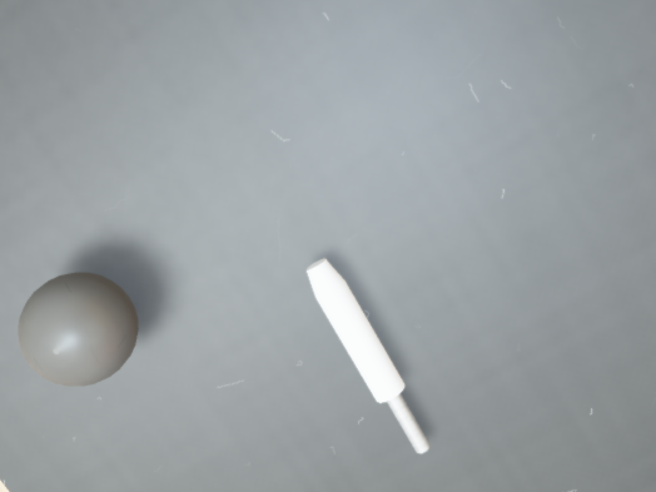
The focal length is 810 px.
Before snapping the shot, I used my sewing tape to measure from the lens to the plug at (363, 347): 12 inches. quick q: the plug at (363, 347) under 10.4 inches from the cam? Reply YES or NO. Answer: NO
